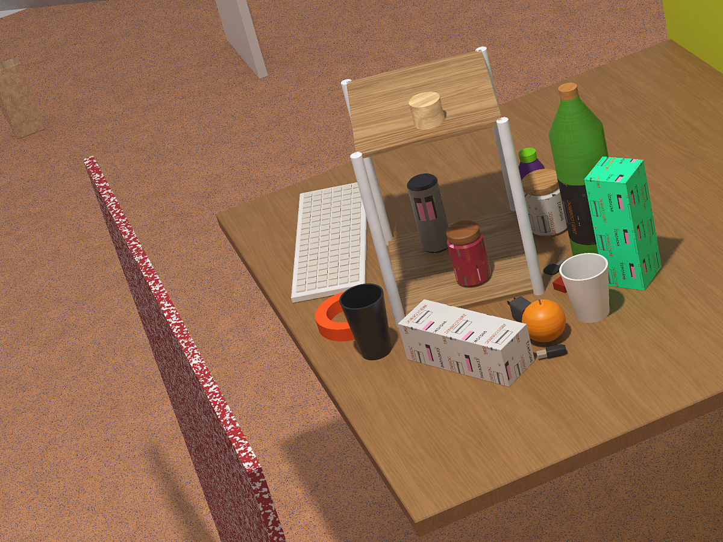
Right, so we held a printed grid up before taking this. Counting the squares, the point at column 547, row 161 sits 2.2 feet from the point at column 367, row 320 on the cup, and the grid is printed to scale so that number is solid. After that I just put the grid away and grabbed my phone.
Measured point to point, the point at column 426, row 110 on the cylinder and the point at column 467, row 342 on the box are 1.3 feet apart.
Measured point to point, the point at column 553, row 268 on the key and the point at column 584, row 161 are 0.7 feet apart.
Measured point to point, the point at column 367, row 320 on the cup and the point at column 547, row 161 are 2.2 feet apart.
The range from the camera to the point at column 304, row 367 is 15.7 feet.
